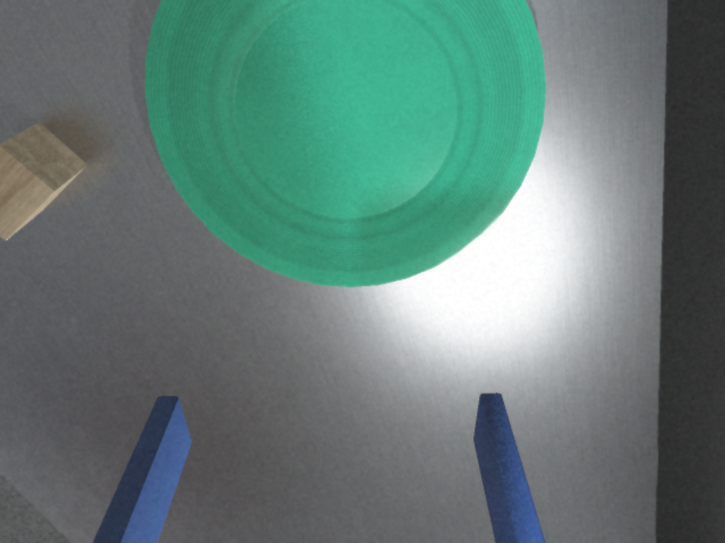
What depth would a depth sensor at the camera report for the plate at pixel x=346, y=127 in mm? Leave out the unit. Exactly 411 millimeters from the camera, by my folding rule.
411
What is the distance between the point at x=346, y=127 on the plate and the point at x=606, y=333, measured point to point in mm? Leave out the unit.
327
